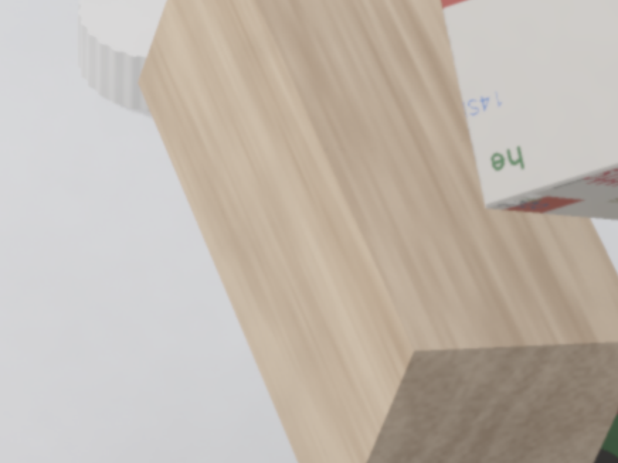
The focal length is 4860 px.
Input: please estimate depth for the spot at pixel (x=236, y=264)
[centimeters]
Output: 122.7 centimeters
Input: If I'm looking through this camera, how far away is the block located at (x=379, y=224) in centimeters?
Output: 116.4 centimeters
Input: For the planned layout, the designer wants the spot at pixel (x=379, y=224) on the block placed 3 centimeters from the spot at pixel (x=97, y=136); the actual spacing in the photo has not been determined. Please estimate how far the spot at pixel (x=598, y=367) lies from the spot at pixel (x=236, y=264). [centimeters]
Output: 11.1 centimeters
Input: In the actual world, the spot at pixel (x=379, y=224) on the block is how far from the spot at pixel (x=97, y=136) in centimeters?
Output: 29.6 centimeters
